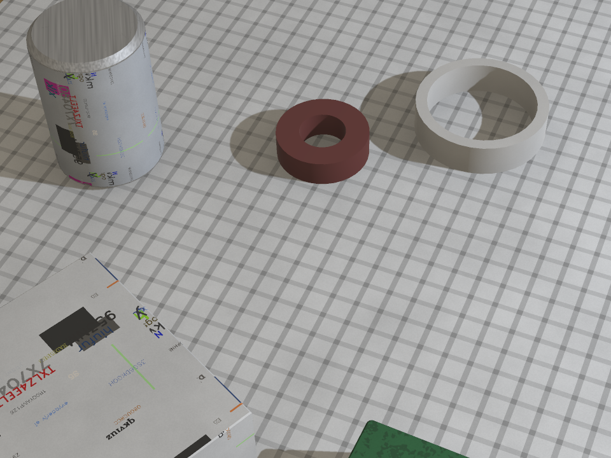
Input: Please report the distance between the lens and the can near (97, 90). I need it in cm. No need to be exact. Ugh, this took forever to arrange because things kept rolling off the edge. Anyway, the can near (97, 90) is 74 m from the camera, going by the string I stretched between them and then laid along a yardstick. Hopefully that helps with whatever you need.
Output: I think there's been a mix-up: it looks like 74cm, not 74 m.
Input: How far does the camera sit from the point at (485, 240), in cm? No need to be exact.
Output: ~77cm
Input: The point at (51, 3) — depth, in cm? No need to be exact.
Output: ~94cm
